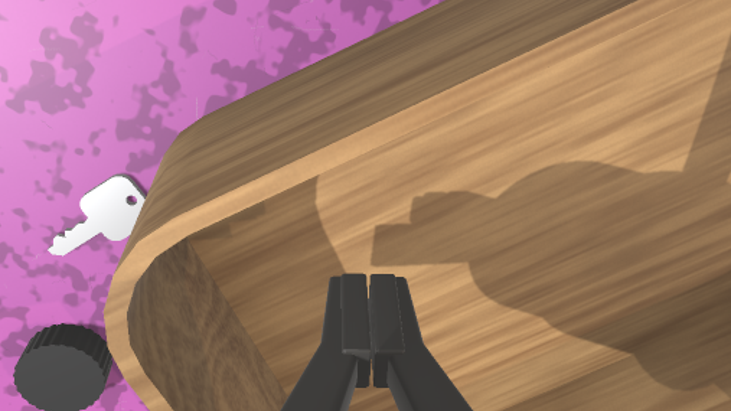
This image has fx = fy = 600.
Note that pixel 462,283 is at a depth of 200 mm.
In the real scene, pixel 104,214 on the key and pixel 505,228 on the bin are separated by 123 mm, point to point.
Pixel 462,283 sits 200 mm from the camera.
